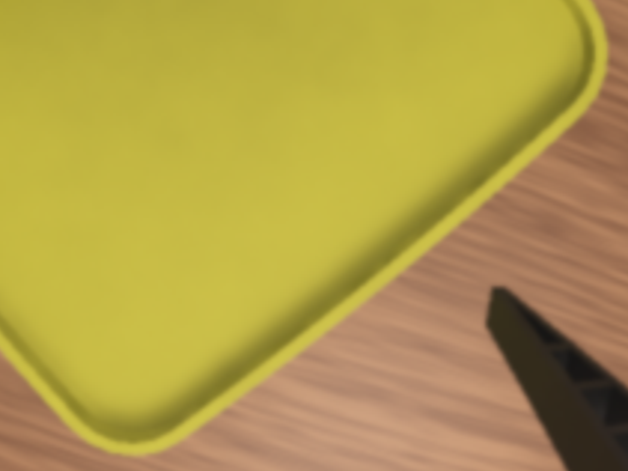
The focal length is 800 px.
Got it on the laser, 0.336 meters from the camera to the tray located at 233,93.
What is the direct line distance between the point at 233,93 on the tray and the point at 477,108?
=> 0.108 meters
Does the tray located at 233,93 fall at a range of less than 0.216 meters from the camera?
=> No
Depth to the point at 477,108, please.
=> 0.346 meters
